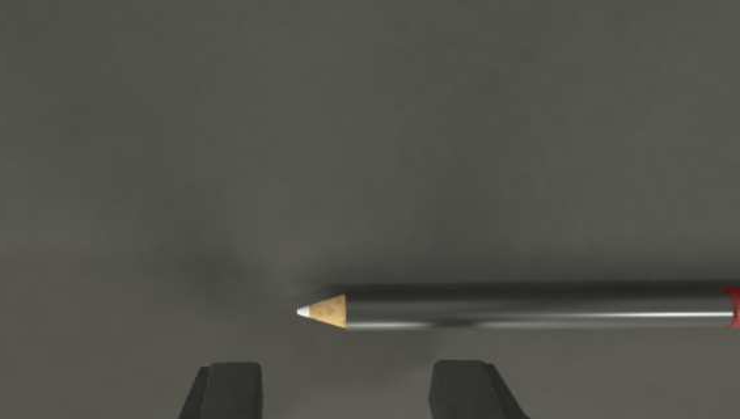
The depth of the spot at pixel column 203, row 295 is 11 cm.
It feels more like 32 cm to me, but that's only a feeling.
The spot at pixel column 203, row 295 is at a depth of 11 cm.
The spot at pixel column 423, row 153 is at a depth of 10 cm.
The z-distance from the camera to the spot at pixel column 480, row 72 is 9 cm.
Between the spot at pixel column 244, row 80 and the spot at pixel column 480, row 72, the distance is 4 cm.
